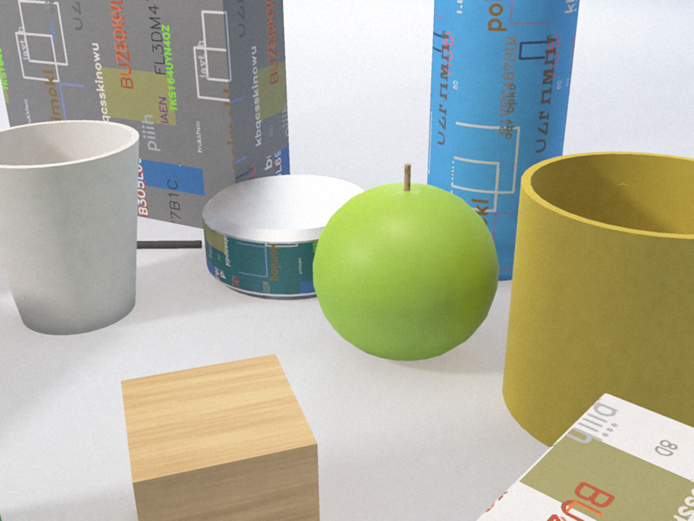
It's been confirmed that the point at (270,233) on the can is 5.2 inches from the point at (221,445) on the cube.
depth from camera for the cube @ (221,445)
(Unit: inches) 6.1
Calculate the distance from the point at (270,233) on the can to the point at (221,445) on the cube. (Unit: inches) 5.2
